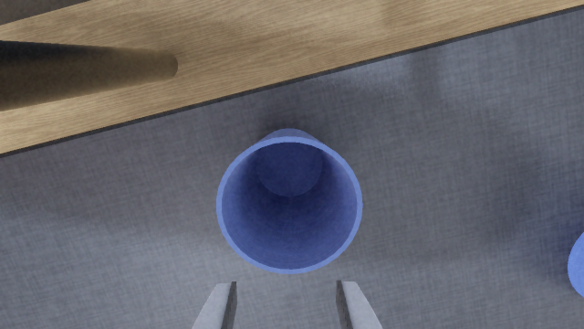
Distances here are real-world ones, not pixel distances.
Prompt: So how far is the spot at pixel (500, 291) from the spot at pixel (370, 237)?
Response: ~0.127 m

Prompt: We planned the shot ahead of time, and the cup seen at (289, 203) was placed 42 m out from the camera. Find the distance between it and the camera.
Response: That 42 m doesn't fit this picture. I'd estimate 0.307 m.

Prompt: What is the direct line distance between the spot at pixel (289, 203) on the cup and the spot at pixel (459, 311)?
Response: ~0.184 m

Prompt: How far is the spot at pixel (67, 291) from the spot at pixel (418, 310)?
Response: ~0.304 m

